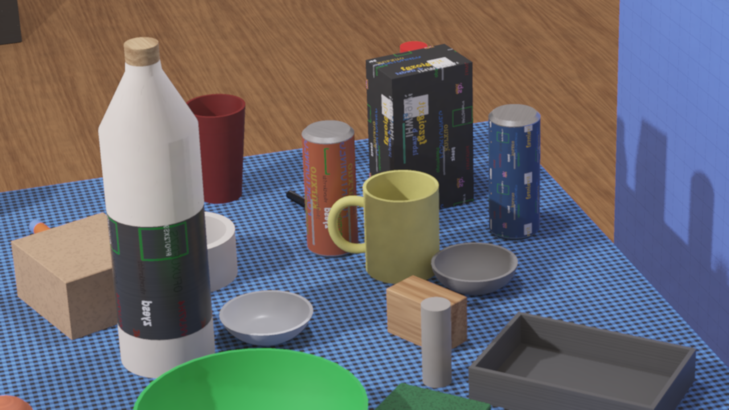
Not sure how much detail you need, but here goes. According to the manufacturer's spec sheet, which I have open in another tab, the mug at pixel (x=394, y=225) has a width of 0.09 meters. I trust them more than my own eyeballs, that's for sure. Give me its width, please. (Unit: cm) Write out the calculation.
Physical span = 9.0 cm (from the question)
No estimate is needed, so the answer is 9.0 cm.
